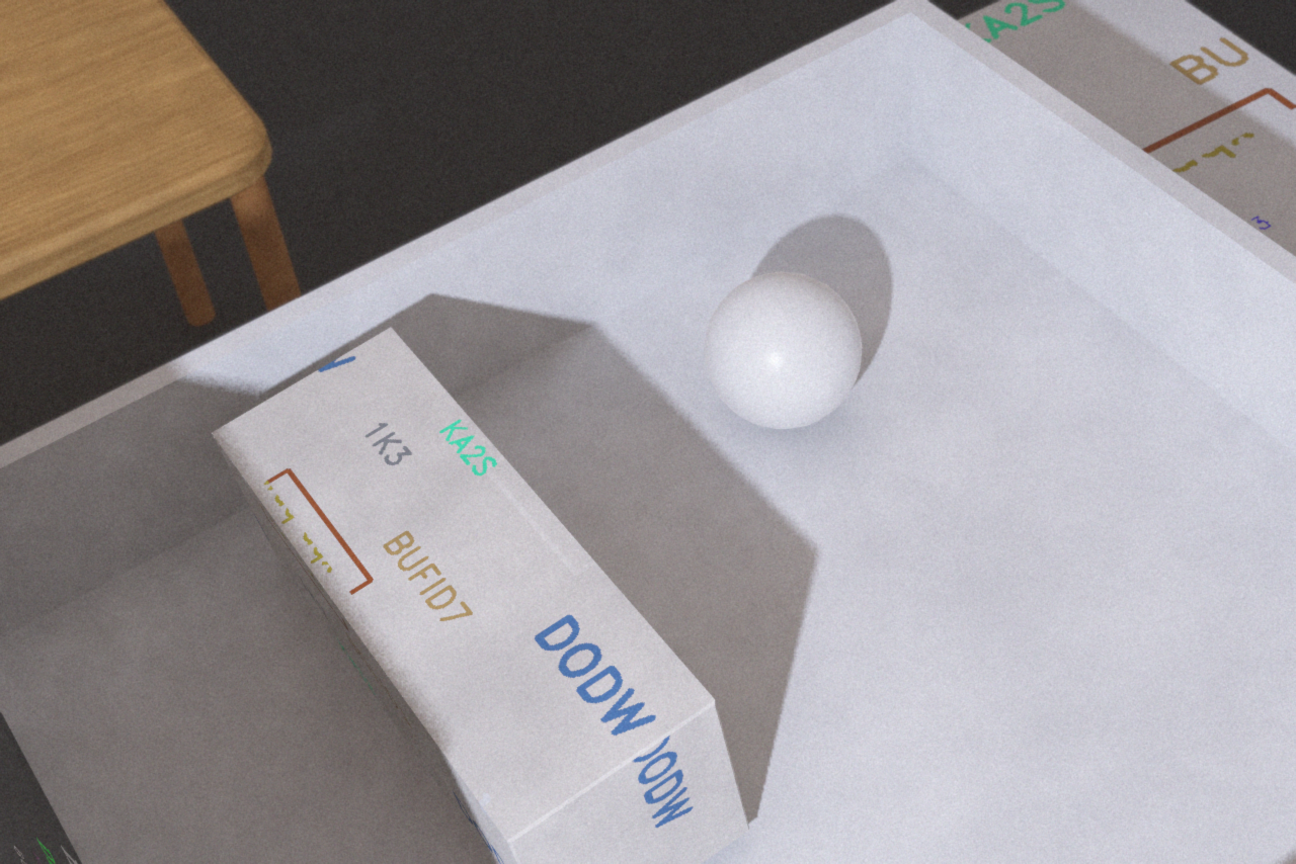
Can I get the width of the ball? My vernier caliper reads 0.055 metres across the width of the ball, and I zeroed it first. 0.055 metres
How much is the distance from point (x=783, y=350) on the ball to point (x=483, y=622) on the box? 0.164 metres
